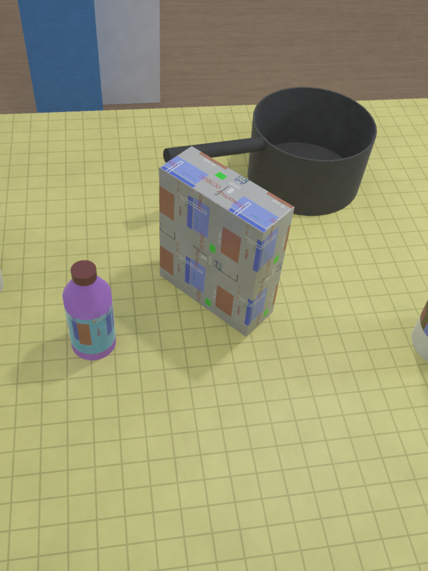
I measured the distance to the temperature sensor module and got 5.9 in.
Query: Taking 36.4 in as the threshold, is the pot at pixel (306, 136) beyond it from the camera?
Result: yes
